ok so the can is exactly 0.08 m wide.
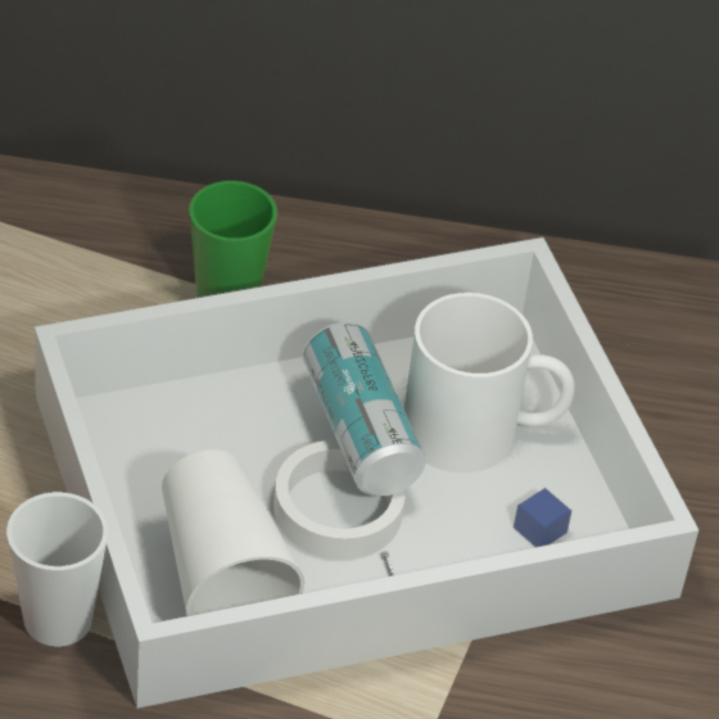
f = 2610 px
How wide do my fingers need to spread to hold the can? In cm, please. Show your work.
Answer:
Actual span ≈ 8.0 cm (from the question)
No estimate is needed, so the answer is 8.0 cm.
